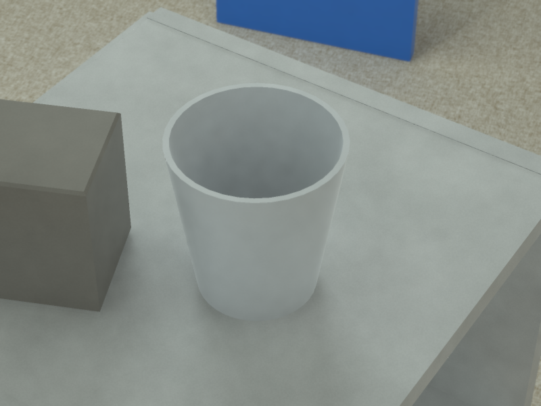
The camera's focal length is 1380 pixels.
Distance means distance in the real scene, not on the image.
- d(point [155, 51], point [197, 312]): 21.7 cm
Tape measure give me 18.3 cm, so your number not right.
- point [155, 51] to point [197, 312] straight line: 18.3 cm
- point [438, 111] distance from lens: 237.8 cm
